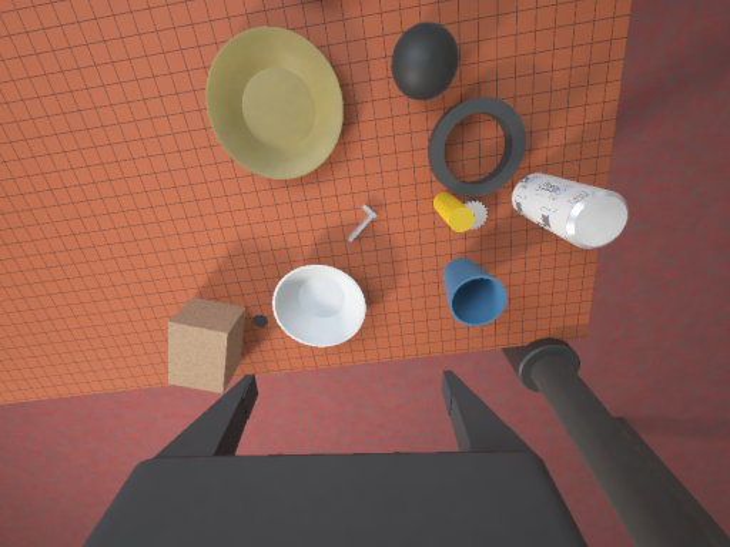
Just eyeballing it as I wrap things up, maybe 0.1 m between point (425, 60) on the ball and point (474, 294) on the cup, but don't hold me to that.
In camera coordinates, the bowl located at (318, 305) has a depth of 0.48 m.
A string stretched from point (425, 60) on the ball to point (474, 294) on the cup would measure 0.28 m.
